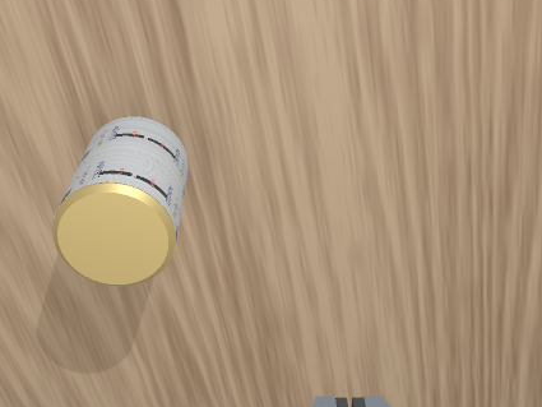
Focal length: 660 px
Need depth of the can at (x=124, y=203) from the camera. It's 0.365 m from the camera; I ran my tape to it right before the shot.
0.365 m
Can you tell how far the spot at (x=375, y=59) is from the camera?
0.437 m
